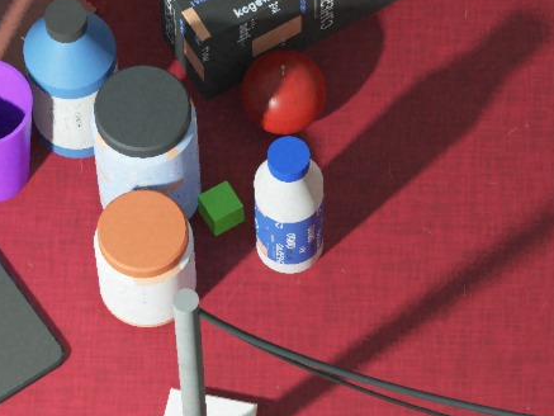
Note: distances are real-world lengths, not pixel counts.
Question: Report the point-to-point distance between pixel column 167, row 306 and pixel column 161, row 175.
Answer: roughly 0.1 m

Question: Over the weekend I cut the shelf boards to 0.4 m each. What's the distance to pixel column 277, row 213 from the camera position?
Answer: roughly 2.5 m

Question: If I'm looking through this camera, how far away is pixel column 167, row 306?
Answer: roughly 2.54 m

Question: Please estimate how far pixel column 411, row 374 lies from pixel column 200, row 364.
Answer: roughly 0.26 m

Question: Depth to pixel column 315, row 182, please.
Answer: roughly 2.5 m

